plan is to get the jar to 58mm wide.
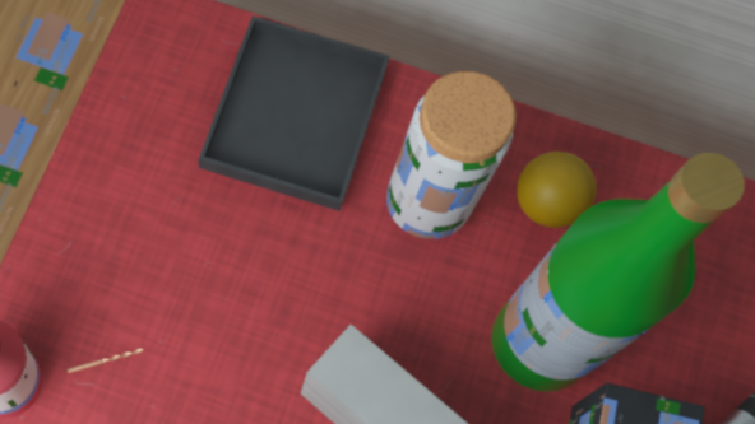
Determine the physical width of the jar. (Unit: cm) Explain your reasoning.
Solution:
Depth ≈ 72.9 cm
Endpoints: (407, 134), (491, 176)
Apparent size = √((491 − 407)² + (176 − 134)²) = 94 px
Focal length ≈ 1110 px
Real size = depth × apparent size / focal length = 72.9 × 94 / 1110 = 6.2 cm
